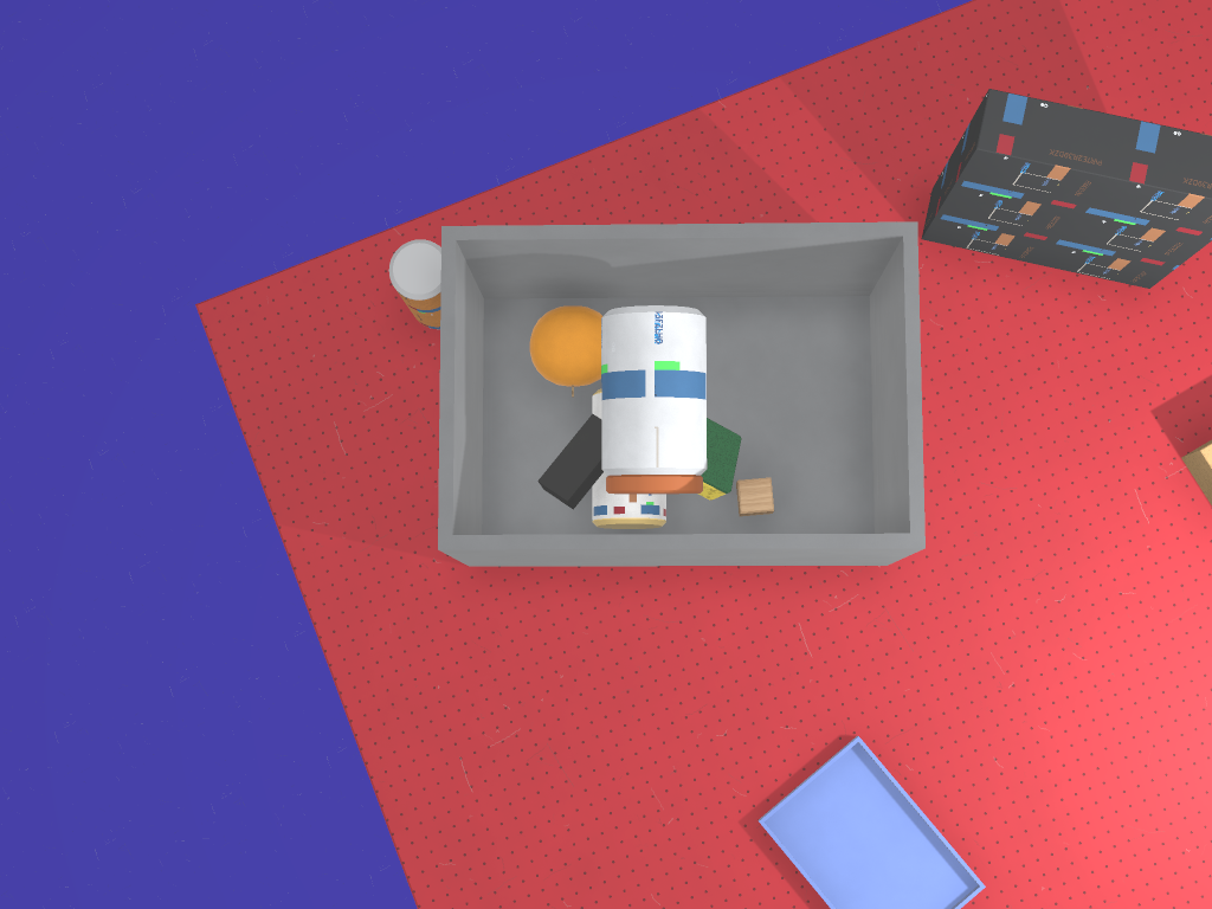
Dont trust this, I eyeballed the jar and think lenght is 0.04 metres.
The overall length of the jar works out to 0.15 metres.
